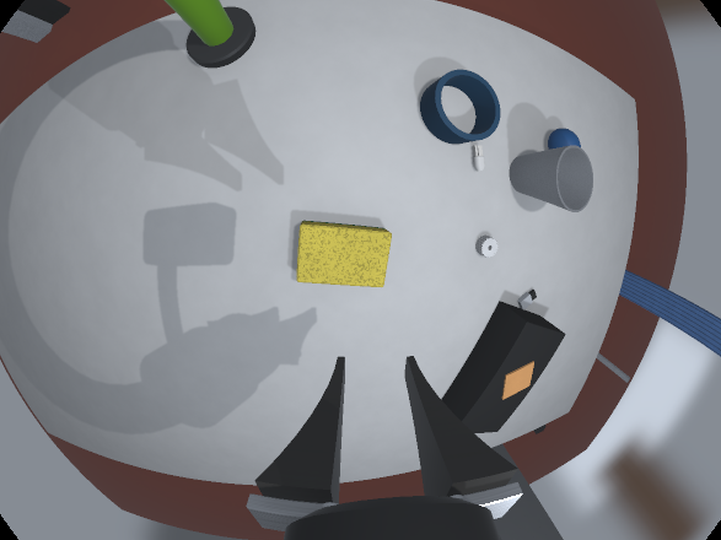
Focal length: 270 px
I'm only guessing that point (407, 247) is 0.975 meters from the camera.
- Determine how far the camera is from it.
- About 0.353 meters.
